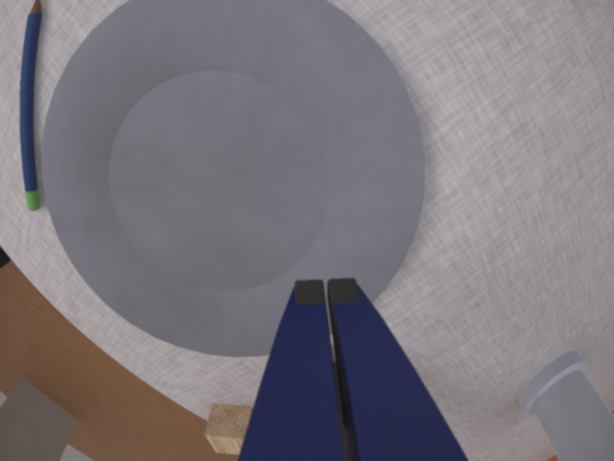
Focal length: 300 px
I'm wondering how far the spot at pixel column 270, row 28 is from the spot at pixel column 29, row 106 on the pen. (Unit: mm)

143 millimeters

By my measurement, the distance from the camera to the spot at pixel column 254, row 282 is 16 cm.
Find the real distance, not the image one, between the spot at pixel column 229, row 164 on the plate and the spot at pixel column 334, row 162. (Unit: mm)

47 millimeters

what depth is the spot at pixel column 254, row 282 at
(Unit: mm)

160 millimeters

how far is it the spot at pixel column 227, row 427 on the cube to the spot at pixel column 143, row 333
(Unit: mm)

98 millimeters

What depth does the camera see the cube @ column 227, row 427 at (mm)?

196 millimeters

